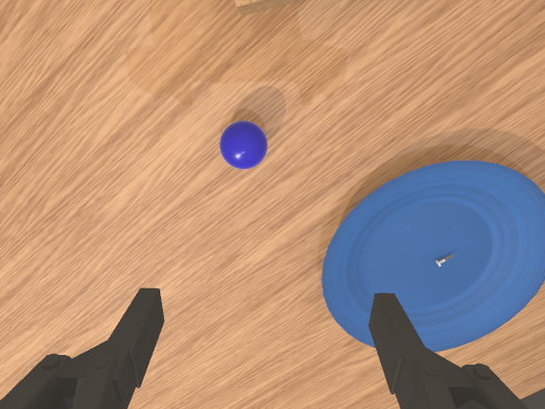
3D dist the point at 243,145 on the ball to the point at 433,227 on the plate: 21.1 centimeters
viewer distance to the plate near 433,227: 34.8 centimeters
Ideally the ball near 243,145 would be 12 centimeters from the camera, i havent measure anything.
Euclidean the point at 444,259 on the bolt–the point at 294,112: 21.7 centimeters
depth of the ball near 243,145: 26.7 centimeters
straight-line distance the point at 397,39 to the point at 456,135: 10.2 centimeters
